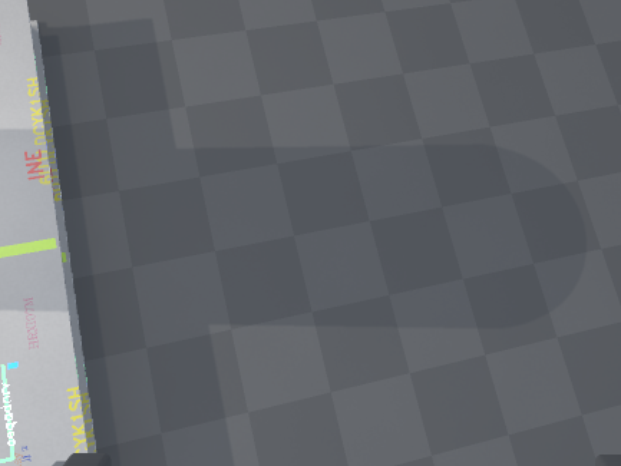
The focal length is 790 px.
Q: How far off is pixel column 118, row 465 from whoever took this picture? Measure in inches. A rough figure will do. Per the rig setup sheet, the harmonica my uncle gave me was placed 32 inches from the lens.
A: 7 inches
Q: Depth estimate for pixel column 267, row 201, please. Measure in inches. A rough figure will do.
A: 8 inches
